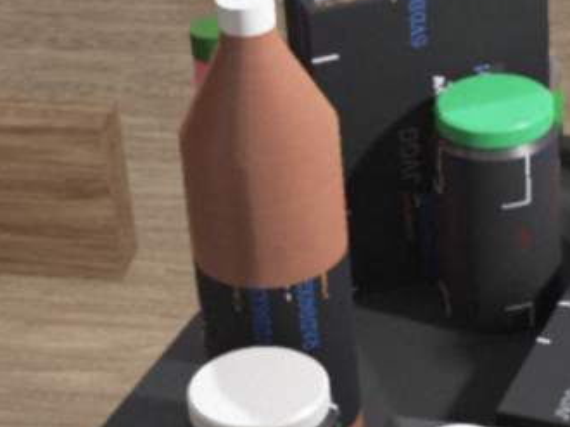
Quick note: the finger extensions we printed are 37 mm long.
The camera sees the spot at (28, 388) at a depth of 2682 mm.
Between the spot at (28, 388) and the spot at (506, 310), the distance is 1336 mm.
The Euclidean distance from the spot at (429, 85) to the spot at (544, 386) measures 252 mm.
